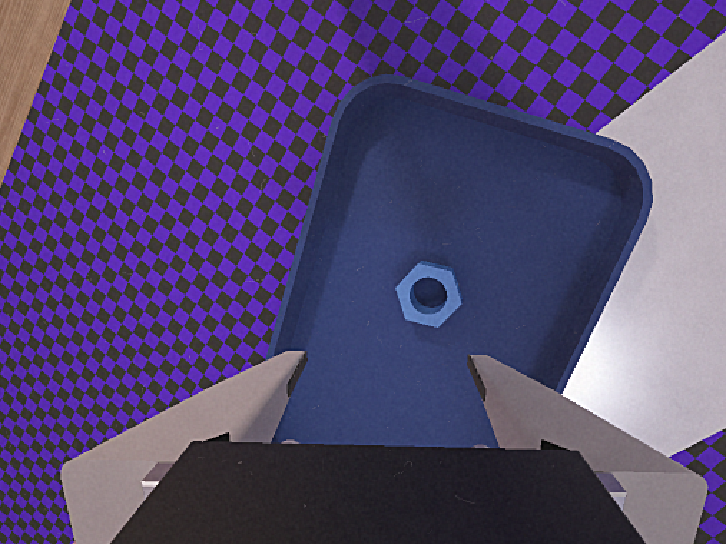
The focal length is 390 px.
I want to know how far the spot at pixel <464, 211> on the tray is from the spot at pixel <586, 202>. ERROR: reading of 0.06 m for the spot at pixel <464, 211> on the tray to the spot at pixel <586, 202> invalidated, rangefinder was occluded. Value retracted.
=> ~0.075 m.
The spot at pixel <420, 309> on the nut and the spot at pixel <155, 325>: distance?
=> ~0.229 m.
